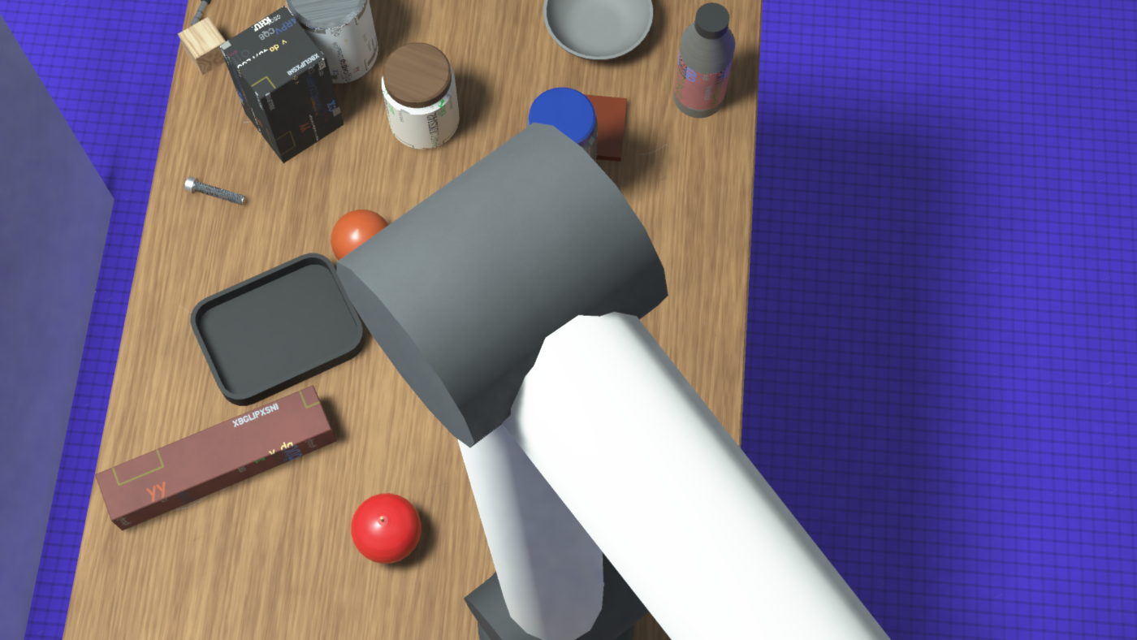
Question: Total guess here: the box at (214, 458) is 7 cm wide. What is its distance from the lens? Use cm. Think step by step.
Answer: True span ≈ 5.4 cm
Edges: (203, 430), (226, 487)
Span in the image = sqrt((226 - 203)^2 + (487 - 430)^2) = 61 px
Focal length ≈ 1590 px
Distance = focal length * true span / span in the image = 1590 * 5.4 / 61 = 140.8 cm
